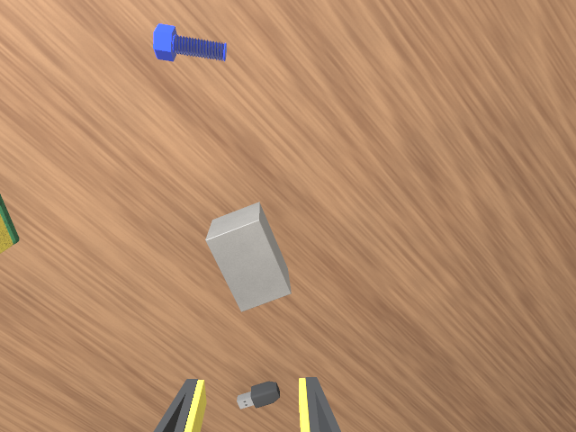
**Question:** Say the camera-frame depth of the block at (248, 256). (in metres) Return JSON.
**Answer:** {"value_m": 0.224}

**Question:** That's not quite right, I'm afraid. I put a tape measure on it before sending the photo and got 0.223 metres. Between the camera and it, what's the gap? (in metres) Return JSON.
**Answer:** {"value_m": 0.223}

